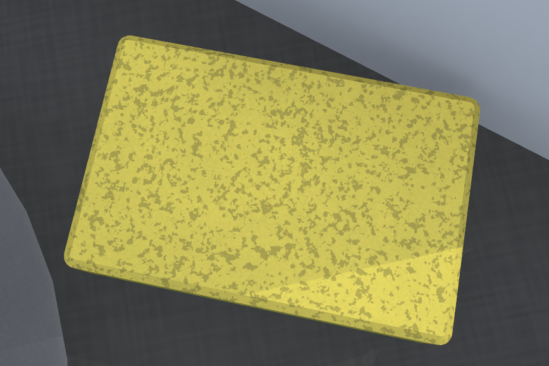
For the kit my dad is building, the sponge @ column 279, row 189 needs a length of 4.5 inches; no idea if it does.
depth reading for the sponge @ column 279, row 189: 7.2 inches
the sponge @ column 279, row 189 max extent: 3.7 inches
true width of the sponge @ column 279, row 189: 2.4 inches
